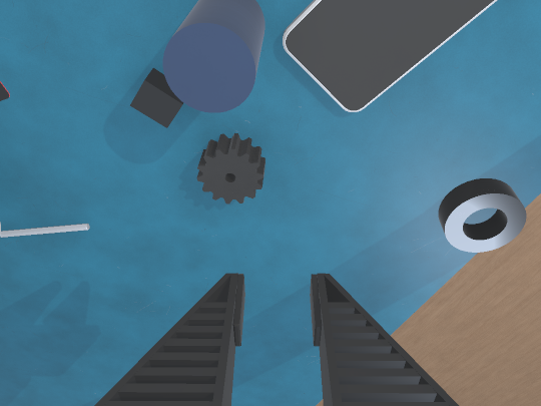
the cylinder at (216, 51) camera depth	201 mm
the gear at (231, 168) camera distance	304 mm
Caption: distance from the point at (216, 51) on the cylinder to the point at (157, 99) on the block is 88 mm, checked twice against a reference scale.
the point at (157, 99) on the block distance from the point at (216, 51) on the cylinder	88 mm
